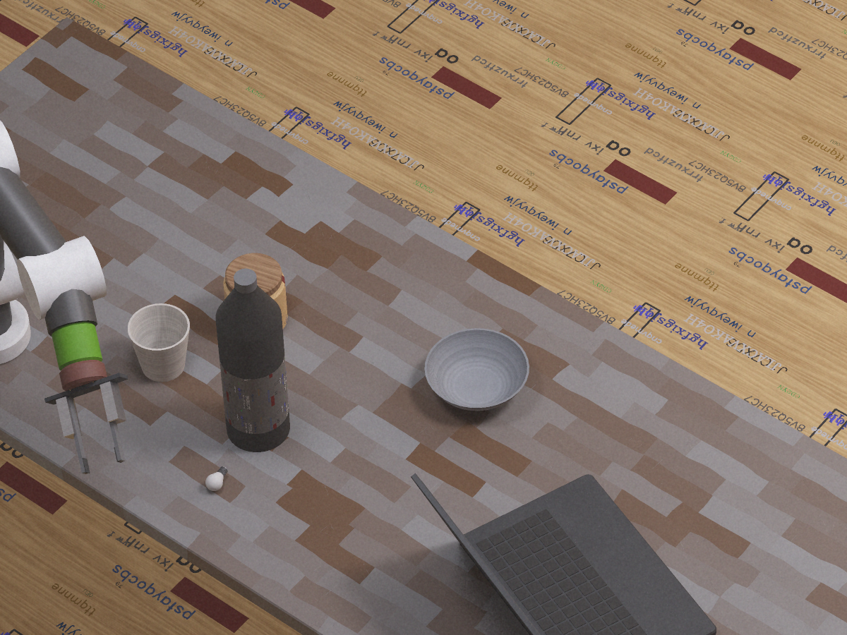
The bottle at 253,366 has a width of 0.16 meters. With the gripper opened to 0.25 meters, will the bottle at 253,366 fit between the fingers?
yep
